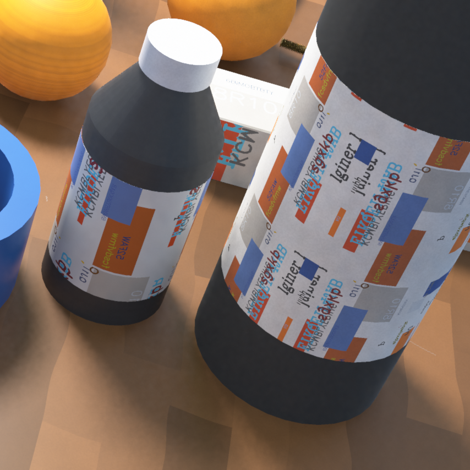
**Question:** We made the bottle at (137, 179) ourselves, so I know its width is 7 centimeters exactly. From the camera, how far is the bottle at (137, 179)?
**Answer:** 64.7 centimeters

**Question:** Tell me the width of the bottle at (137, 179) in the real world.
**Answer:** 7 centimeters

